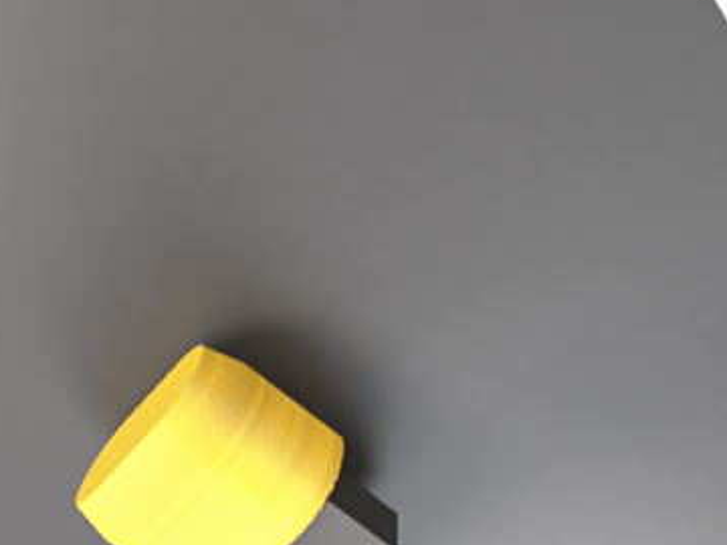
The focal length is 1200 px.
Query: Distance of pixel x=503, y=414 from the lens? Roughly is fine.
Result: 17 cm
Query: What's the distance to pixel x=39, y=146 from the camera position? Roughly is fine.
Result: 15 cm
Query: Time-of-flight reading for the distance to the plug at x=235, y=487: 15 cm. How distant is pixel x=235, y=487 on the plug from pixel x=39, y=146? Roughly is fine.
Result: 5 cm
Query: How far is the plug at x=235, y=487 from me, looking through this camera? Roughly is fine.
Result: 15 cm
